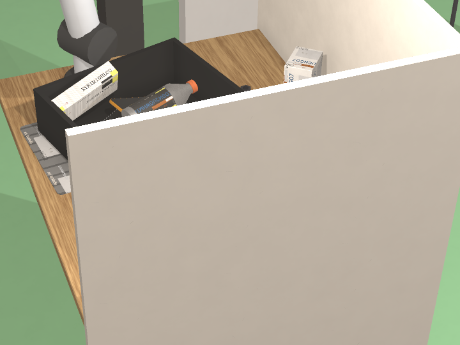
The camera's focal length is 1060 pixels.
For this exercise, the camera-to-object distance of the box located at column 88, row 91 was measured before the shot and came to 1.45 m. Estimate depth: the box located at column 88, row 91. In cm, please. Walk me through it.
Distance ≈ 145.0 cm (as stated)
Answer: 145.0 cm
